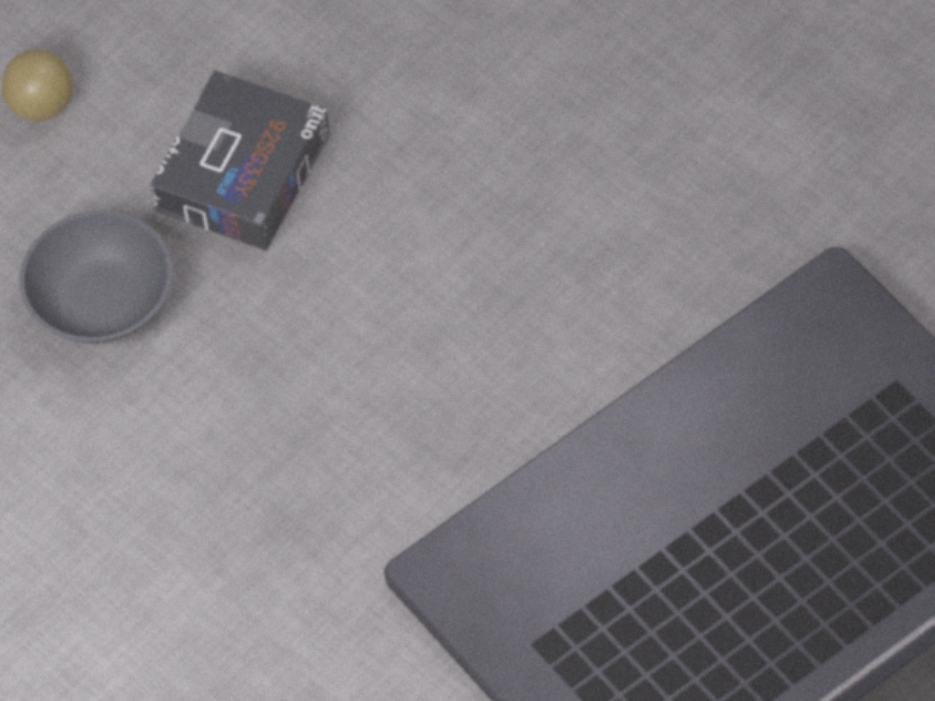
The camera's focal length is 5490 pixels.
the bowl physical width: 0.3 feet
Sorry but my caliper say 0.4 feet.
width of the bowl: 0.4 feet
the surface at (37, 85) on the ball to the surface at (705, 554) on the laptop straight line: 2.3 feet
